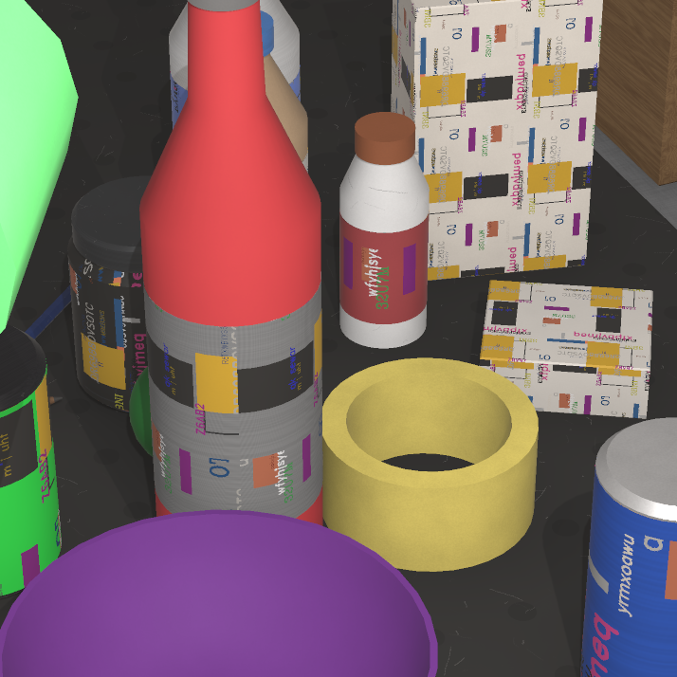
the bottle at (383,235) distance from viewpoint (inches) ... 48.1
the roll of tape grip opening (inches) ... 3.8
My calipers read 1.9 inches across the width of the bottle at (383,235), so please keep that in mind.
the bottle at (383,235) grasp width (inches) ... 1.9
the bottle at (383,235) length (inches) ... 5.3
